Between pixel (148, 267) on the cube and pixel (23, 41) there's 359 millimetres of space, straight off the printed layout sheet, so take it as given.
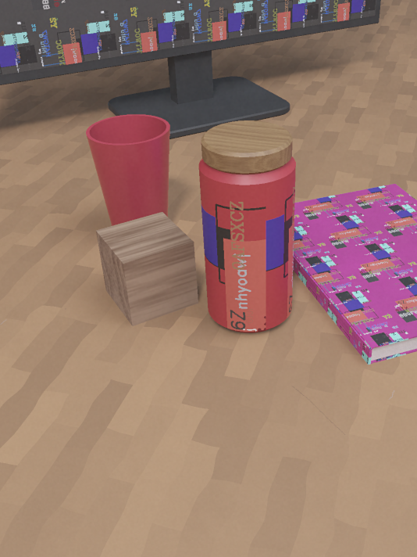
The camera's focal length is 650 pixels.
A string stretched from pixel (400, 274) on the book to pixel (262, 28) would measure 429 millimetres.
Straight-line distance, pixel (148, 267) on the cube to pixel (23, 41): 359 millimetres.
